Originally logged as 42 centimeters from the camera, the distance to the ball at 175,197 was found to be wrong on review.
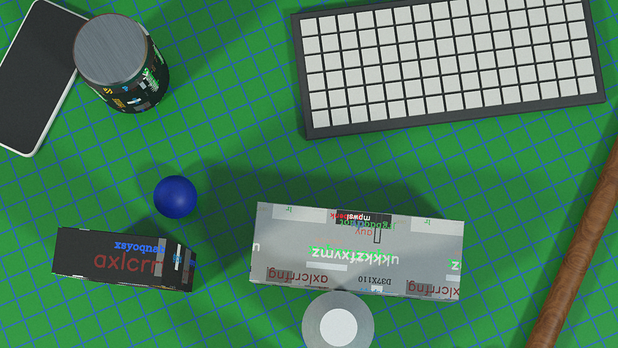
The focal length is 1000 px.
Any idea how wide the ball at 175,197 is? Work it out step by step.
Distance ≈ 96.0 cm
Opposite edges: (159, 212), (190, 181)
Size in pixels = √((190 − 159)² + (212 − 181)²) = 44 px
Actual size = distance × size in pixels / focal length = 96.0 × 44 / 1000 = 4.2 cm
